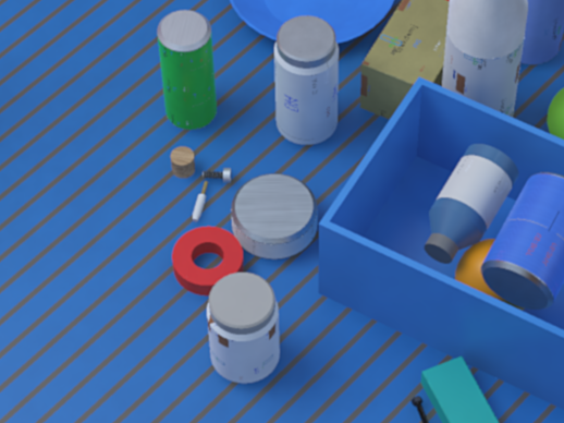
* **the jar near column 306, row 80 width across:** 0.2 feet.
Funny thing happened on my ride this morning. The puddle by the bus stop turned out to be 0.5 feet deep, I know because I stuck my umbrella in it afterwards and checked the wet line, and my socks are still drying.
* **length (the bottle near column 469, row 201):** 0.4 feet.
